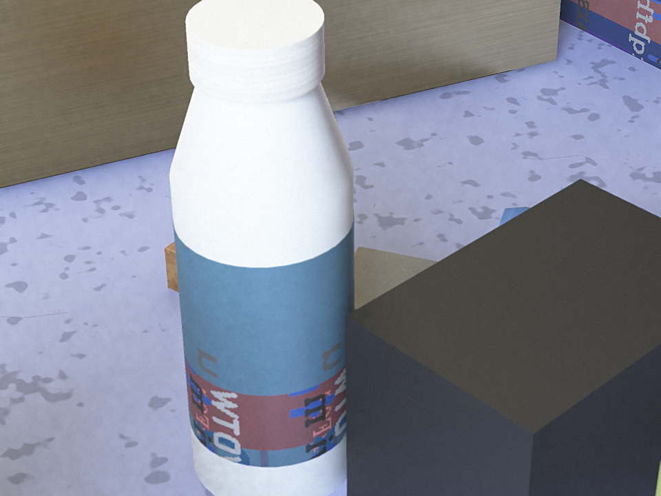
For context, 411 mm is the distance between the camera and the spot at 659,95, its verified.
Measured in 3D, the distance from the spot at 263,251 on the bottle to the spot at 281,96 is 26 mm.
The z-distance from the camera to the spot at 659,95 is 411 mm.
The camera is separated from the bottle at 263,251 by 252 mm.
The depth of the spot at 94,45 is 364 mm.
